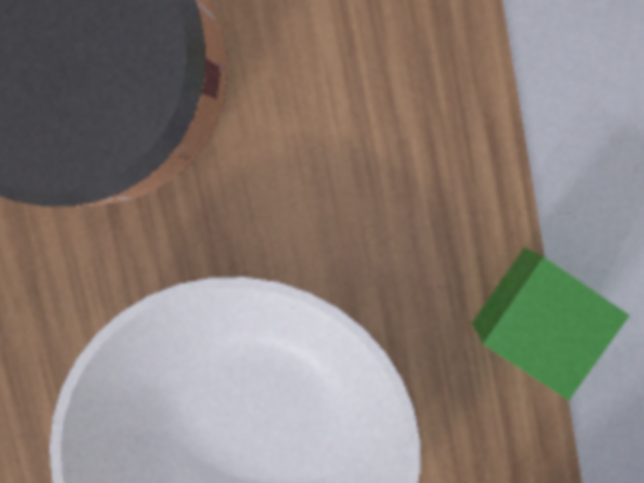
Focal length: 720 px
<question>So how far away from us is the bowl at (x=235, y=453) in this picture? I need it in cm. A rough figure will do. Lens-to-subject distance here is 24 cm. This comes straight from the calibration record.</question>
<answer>24 cm</answer>
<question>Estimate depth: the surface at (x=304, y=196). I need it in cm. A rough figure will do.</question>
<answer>around 23 cm</answer>
